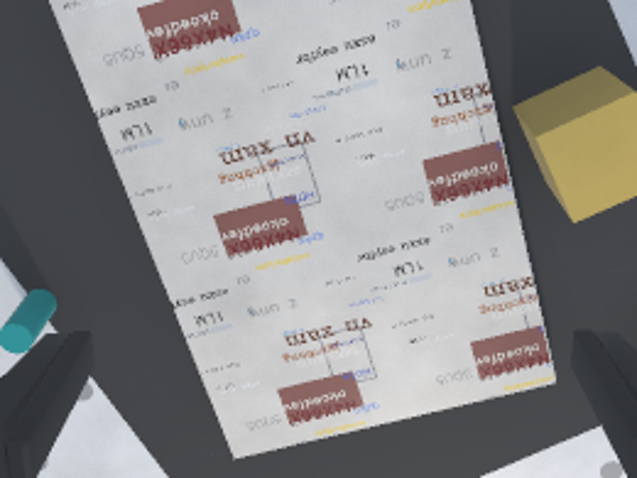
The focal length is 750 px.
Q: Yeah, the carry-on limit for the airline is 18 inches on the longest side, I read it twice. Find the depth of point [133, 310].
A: Roughly 15.1 inches from the viewpoint.
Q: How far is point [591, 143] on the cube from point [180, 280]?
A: Straight line: 7.6 inches.
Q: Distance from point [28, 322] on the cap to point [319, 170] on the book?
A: I'd say 5.9 inches.
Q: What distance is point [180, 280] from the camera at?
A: 14.1 inches, roughly.
